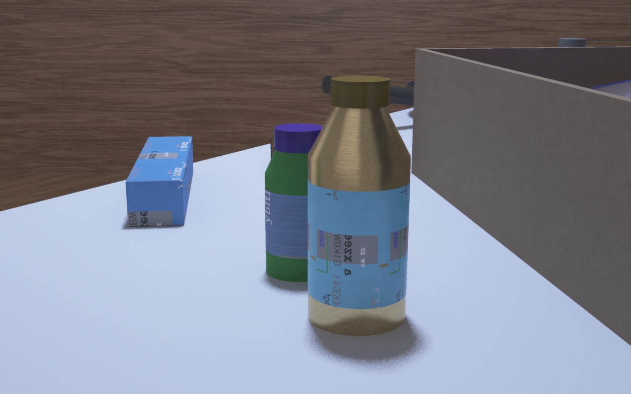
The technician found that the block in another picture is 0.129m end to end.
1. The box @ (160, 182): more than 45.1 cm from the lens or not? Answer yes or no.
Yes
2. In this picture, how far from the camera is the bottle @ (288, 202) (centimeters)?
Approximately 46.7 cm
